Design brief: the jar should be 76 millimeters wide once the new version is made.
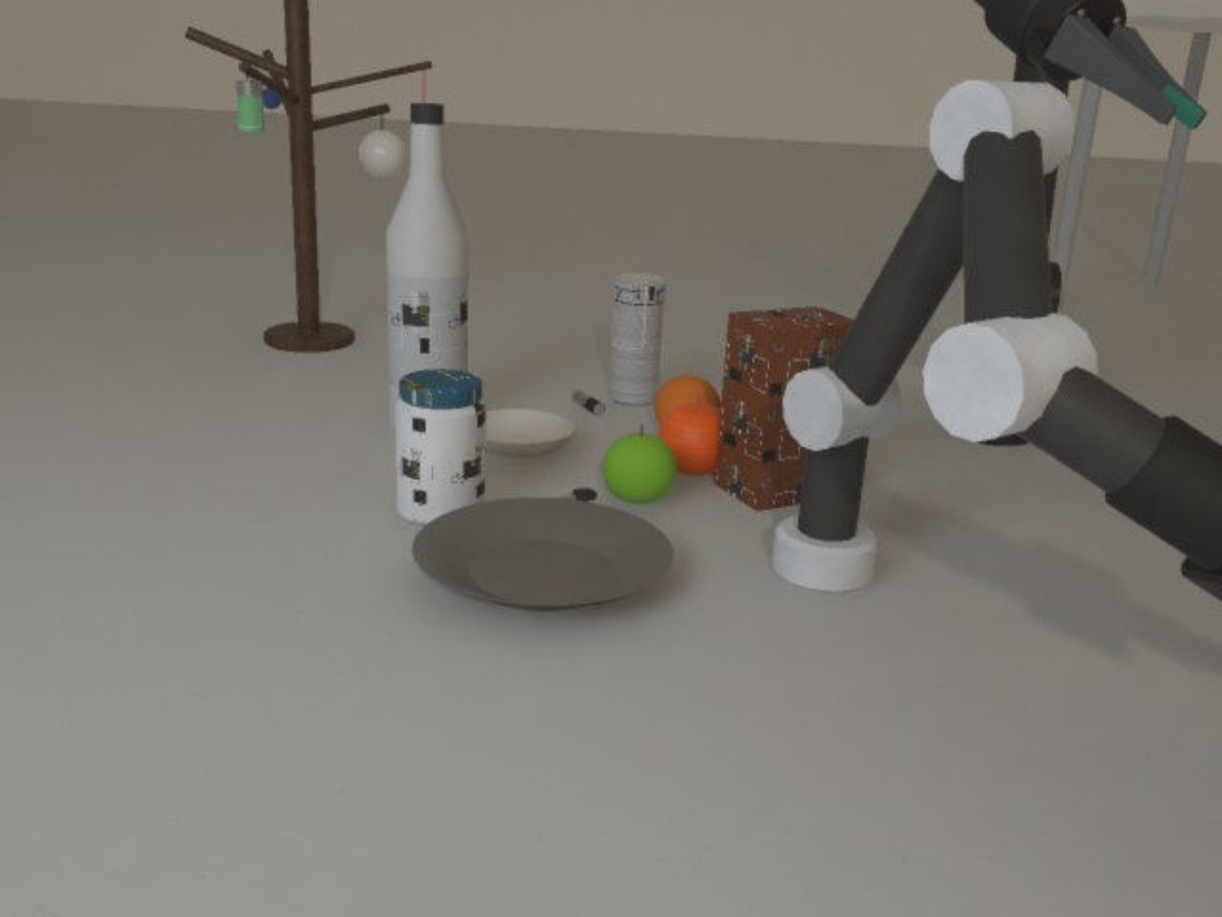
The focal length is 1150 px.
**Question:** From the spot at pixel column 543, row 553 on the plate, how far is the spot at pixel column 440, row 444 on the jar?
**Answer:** I get 113 millimeters.

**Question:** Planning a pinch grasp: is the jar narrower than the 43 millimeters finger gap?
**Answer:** No

